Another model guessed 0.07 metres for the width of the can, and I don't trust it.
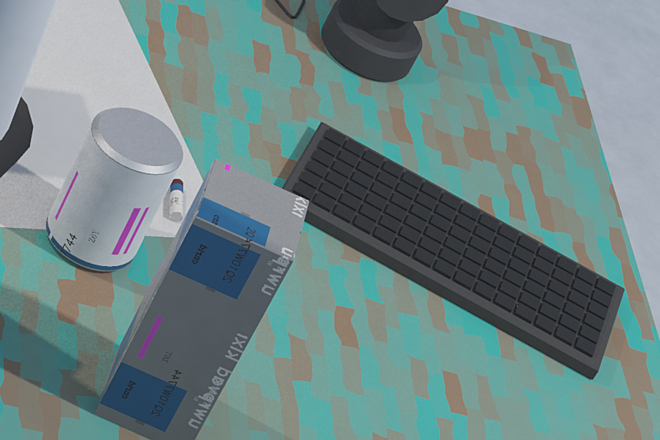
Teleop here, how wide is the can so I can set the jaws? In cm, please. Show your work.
Distance ≈ 182.3 cm
Edges: (70, 168), (157, 211)
Apparent size = sqrt((157 - 70)^2 + (211 - 168)^2) = 97 px
Focal length ≈ 2410 px
True size = distance * apparent size / focal length = 182.3 * 97 / 2410 = 7.3 cm
